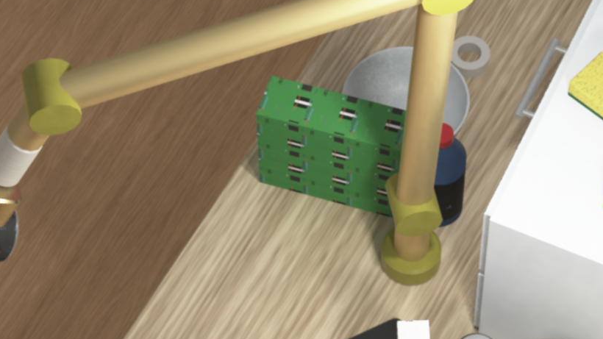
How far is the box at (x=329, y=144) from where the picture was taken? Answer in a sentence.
In camera coordinates, the box at (x=329, y=144) has a depth of 305 centimeters.
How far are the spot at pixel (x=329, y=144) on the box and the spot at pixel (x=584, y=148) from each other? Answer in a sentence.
Going straight from the spot at pixel (x=329, y=144) on the box to the spot at pixel (x=584, y=148) covers 35 centimeters.
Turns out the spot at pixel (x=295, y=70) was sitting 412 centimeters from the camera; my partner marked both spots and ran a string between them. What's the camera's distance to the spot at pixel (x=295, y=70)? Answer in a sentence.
The spot at pixel (x=295, y=70) has a depth from the camera of 412 centimeters.
